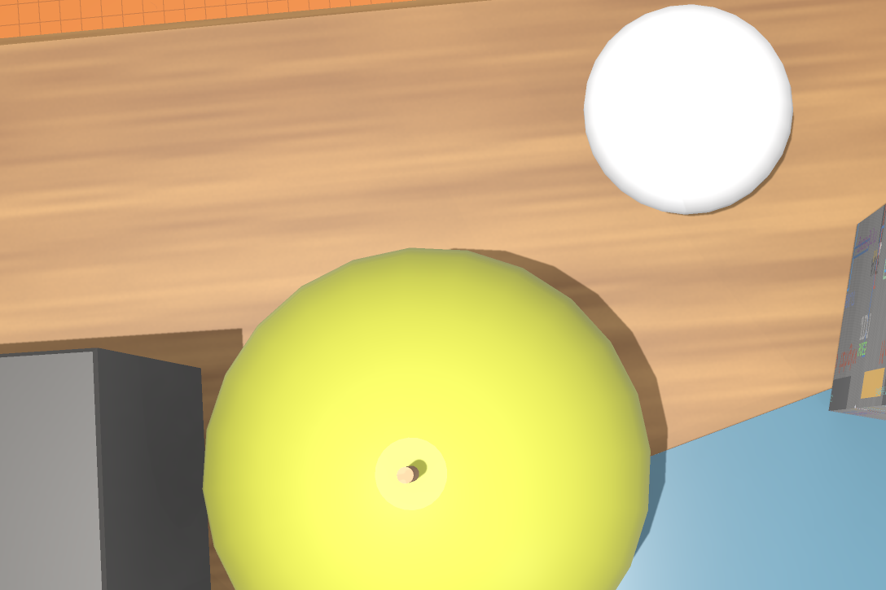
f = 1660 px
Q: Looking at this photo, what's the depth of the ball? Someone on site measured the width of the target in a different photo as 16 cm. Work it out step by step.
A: True size ≈ 3.9 cm
Opposite edges: (613, 182), (761, 35)
Size in the image = √((761 − 613)² + (182 − 35)²) = 209 px
Depth = focal length × true size / size in the image = 1660 × 3.9 / 209 = 31.0 cm
